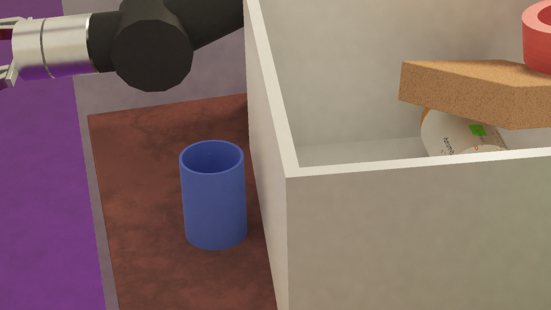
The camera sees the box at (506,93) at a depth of 100 cm.
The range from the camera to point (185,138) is 129 cm.
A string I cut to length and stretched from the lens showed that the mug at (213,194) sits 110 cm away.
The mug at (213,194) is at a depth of 110 cm.
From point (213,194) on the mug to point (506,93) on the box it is 32 cm.
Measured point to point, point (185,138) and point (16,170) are 182 cm apart.
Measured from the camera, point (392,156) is 128 cm away.
